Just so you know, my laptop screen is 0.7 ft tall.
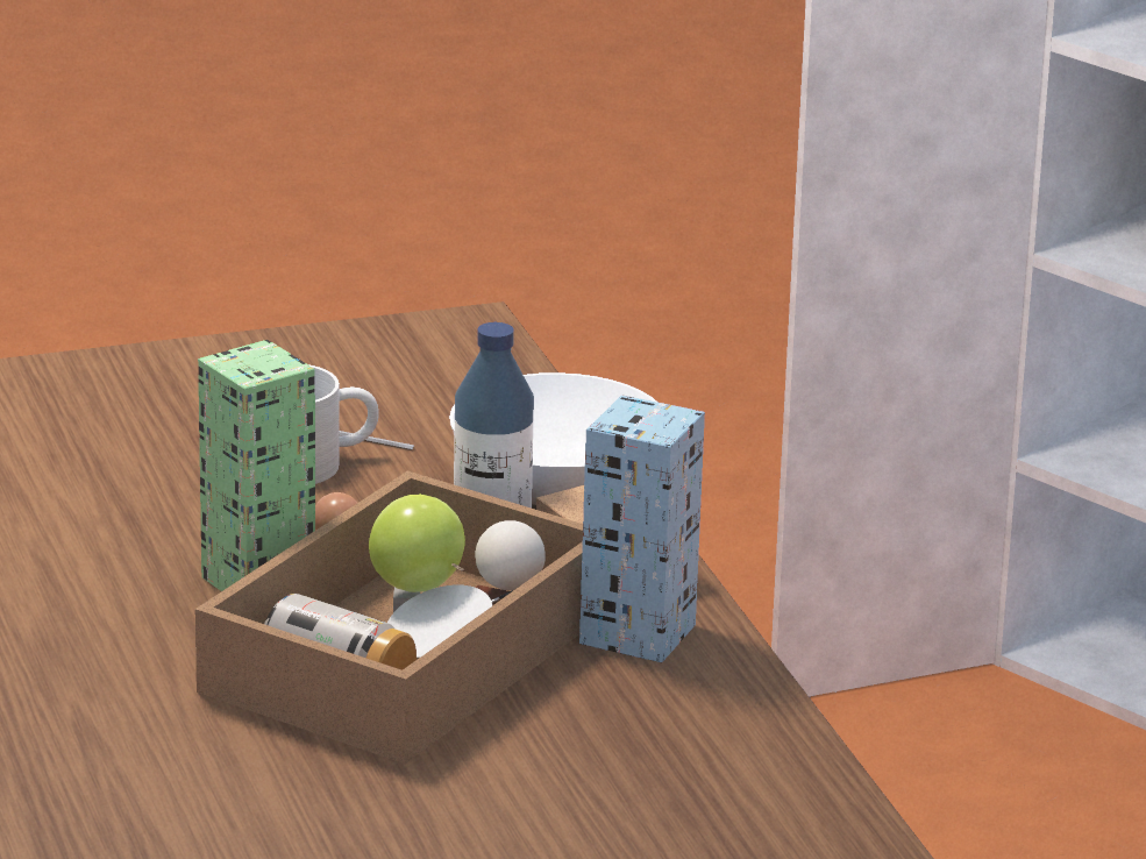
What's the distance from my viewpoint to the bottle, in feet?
11.4 ft.

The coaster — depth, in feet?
Estimated at 11.1 ft.

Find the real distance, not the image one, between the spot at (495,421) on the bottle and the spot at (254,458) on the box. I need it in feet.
Roughly 0.7 ft in a straight line.

